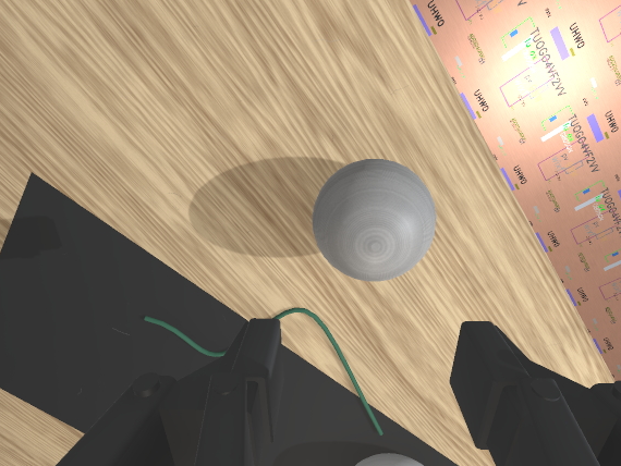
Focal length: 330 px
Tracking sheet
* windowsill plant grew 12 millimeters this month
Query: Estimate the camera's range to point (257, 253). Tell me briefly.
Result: I'd say 239 millimeters.
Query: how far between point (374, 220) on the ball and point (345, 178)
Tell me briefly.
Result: I'd say 27 millimeters.
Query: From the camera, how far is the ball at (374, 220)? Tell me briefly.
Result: Approximately 150 millimeters.
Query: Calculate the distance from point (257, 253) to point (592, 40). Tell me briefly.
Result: Just about 1050 millimeters.
